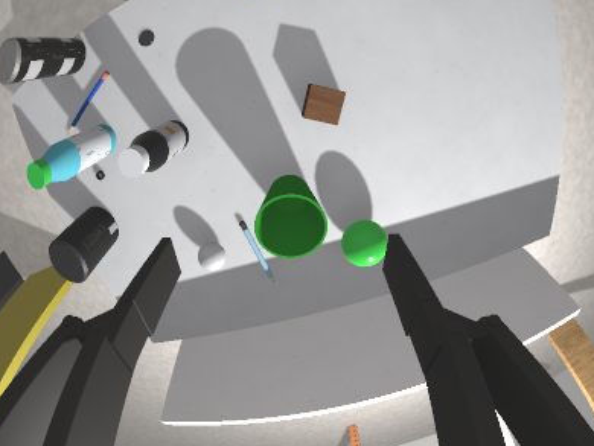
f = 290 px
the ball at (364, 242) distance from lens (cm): 36.4
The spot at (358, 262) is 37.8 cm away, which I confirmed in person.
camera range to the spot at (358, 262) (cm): 37.8
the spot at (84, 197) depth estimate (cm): 37.5
